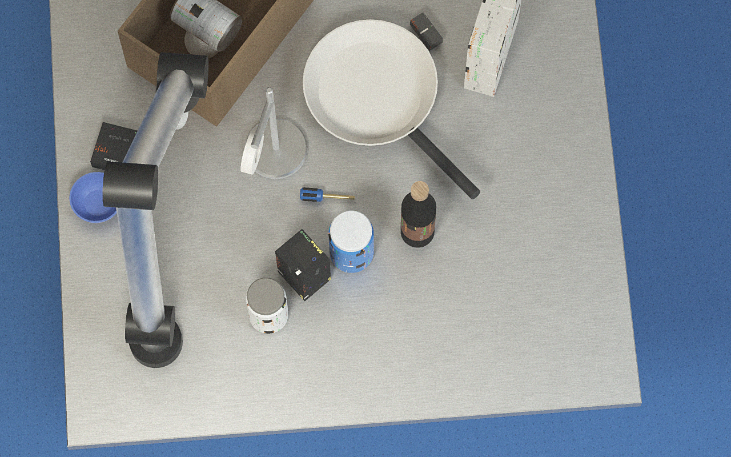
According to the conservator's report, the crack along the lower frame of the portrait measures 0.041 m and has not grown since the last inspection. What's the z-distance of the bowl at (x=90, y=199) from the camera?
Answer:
Roughly 4.21 m.
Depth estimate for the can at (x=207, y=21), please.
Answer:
Roughly 4.17 m.
